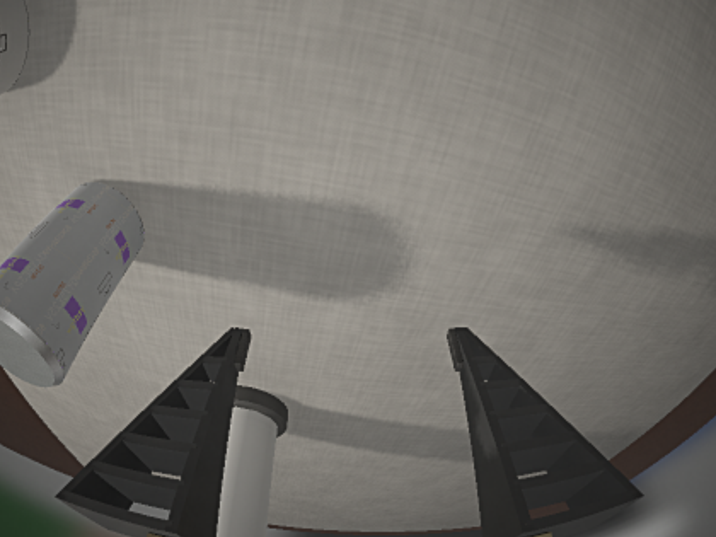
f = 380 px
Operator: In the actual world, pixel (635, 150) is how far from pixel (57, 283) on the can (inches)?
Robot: 13.7
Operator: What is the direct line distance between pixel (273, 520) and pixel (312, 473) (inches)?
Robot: 15.2
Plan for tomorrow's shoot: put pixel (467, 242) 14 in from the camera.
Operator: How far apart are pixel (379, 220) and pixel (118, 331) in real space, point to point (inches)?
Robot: 10.2
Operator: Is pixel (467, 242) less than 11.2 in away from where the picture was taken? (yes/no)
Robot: yes
